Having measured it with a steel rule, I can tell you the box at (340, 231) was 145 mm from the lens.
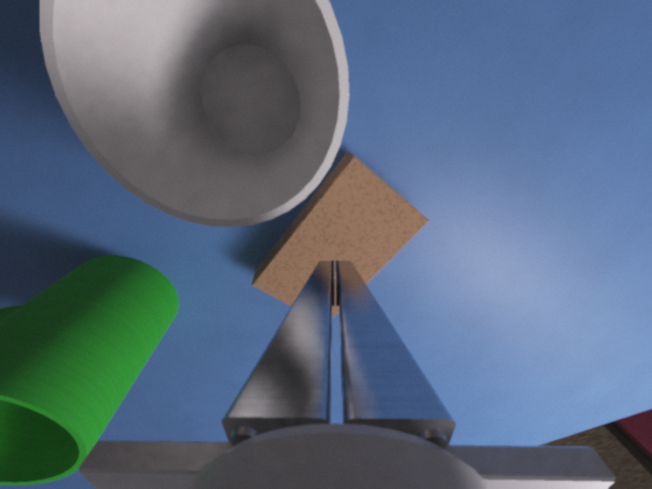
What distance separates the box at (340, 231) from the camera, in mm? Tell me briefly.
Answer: Along the camera's viewing axis, the box at (340, 231) is 145 mm out.
